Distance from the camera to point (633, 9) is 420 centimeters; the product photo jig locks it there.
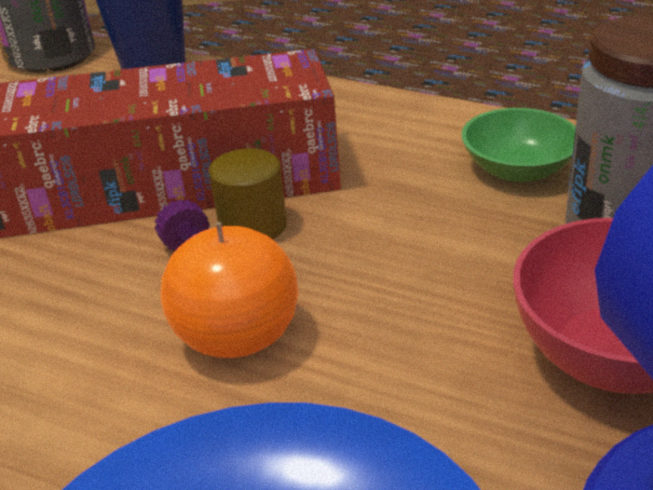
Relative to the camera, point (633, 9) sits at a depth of 420 centimeters.
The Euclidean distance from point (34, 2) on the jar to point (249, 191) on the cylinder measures 39.6 centimeters.
